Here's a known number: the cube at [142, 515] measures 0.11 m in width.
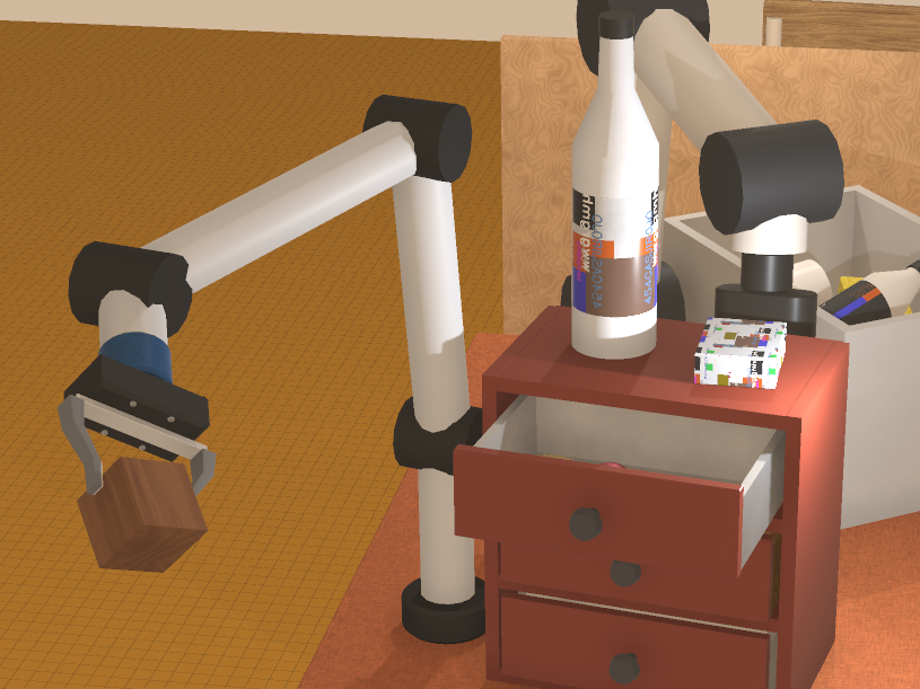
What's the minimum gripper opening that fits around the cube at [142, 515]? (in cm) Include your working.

Real size ≈ 11.0 cm (as stated)
Answer: 11.0 cm
